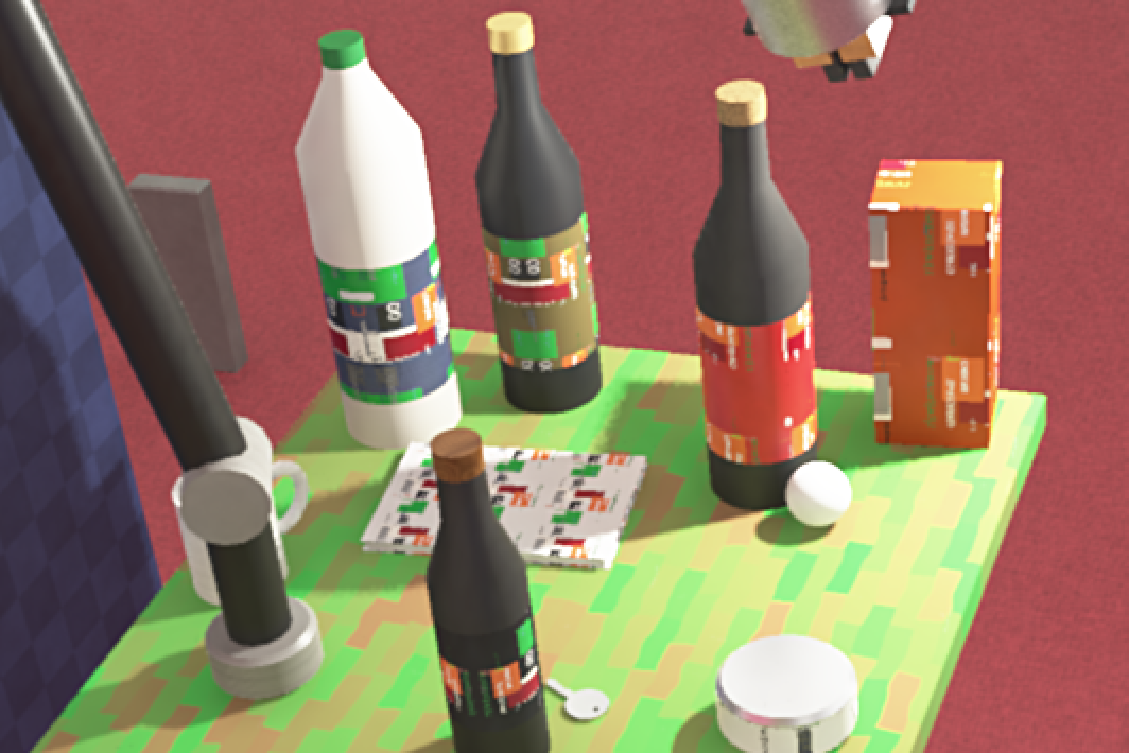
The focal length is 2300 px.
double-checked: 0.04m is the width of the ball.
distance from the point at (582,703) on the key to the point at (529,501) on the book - 0.21m
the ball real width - 0.04m
